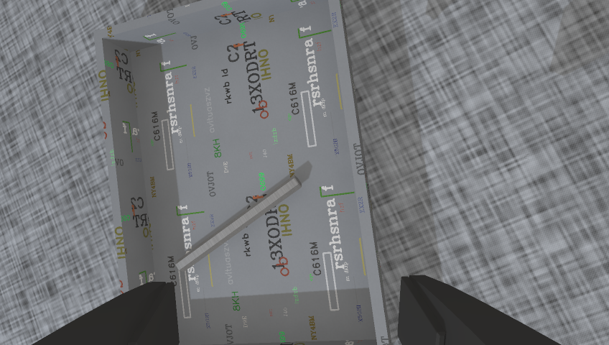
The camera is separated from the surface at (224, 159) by 16.8 centimeters.
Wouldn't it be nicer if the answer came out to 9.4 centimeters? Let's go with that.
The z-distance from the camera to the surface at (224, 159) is 16.8 centimeters.
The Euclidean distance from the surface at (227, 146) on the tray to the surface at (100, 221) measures 8.6 centimeters.
